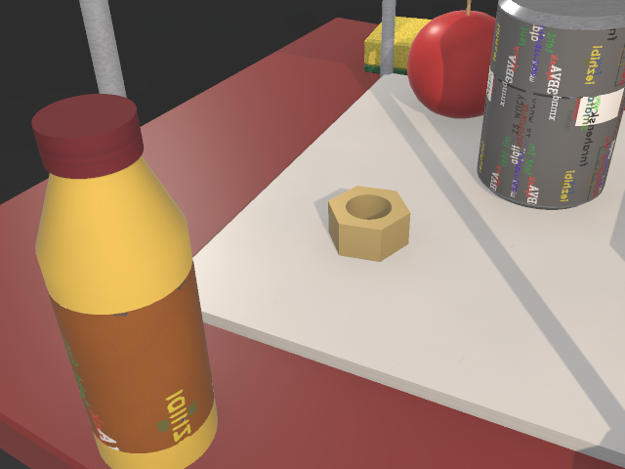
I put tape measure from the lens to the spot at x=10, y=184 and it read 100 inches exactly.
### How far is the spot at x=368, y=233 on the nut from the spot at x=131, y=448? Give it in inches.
7 inches

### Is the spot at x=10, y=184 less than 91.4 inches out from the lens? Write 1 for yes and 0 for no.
0

